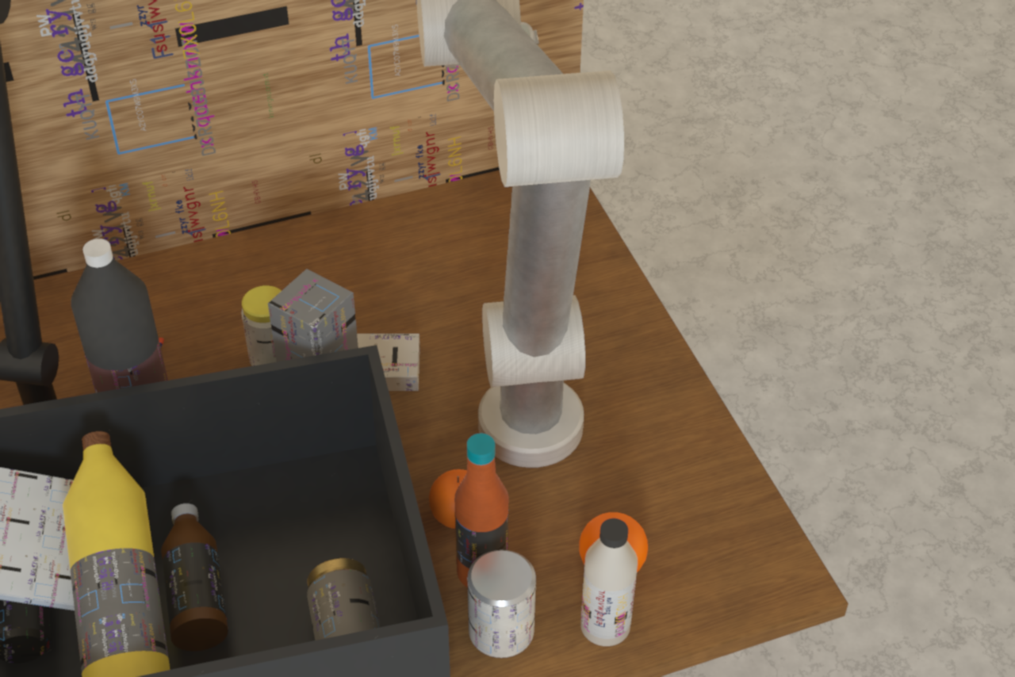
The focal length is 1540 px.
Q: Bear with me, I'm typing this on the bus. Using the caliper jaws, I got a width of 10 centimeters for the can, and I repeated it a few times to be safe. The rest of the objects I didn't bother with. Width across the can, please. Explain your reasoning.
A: Physical span ≈ 10.0 cm (from the question)
No estimate is needed, so the answer is 10.0 cm.
